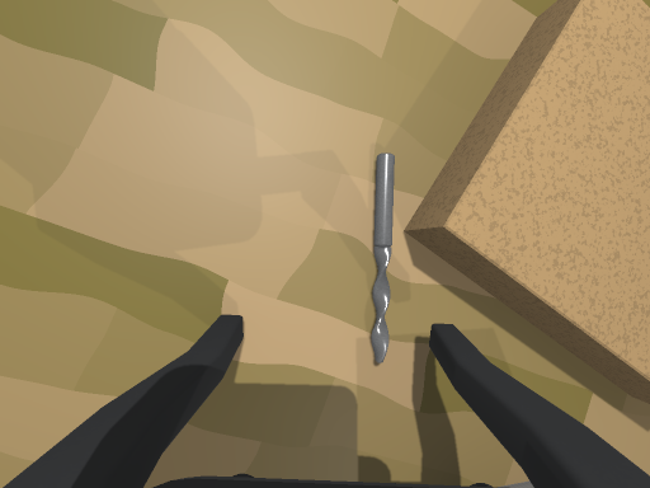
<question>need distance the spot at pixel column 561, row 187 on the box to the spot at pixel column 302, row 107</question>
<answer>The straight-line distance between the spot at pixel column 561, row 187 on the box and the spot at pixel column 302, row 107 is 11.1 centimeters.</answer>
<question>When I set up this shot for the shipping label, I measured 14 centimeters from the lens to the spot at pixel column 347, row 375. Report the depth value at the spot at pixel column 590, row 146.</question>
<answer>Relative to the camera, the spot at pixel column 590, row 146 sits at a depth of 12.5 centimeters.</answer>
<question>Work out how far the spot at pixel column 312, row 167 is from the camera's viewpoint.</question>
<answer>The spot at pixel column 312, row 167 has a depth from the camera of 13.8 centimeters.</answer>
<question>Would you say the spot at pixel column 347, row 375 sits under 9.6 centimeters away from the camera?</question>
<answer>No</answer>
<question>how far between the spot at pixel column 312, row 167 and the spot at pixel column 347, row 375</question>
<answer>The Euclidean distance from the spot at pixel column 312, row 167 to the spot at pixel column 347, row 375 measures 9.3 centimeters.</answer>
